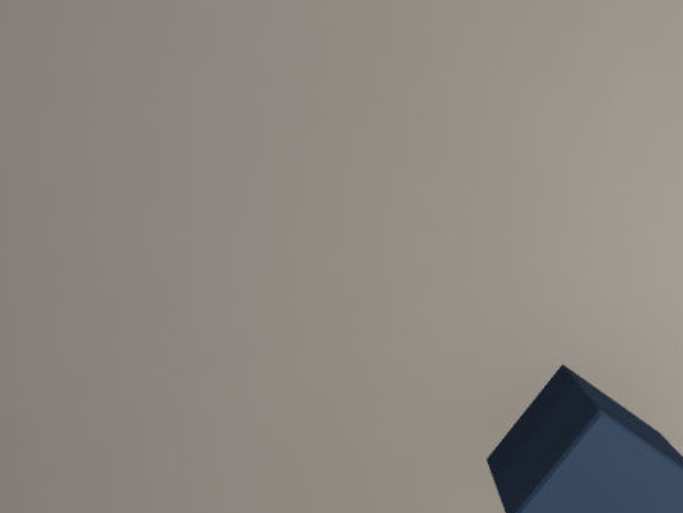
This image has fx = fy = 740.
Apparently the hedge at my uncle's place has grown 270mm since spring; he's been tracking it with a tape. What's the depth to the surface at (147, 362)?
around 249mm
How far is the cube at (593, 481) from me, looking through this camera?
around 208mm
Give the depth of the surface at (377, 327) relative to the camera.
around 245mm
